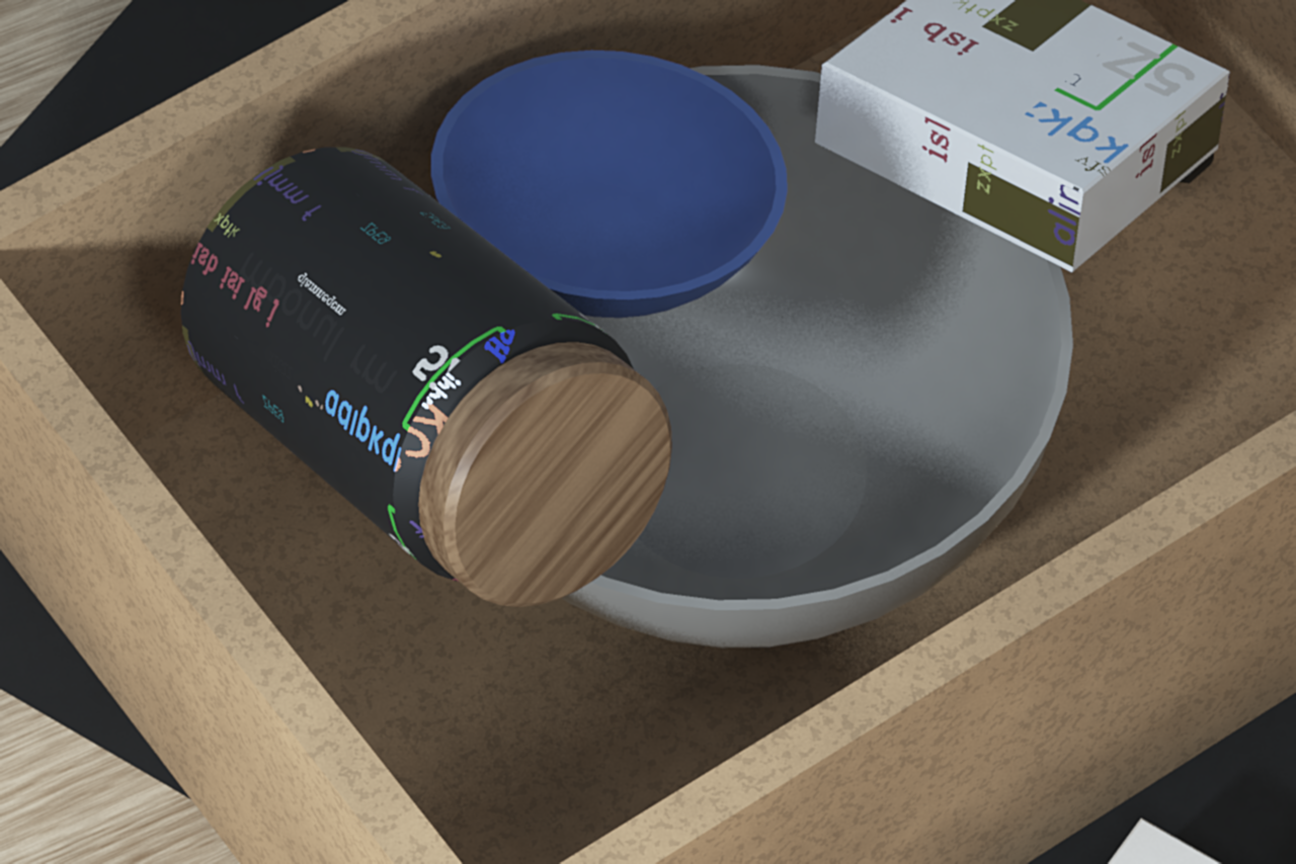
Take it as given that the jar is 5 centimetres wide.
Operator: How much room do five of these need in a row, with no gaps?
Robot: 25 centimetres
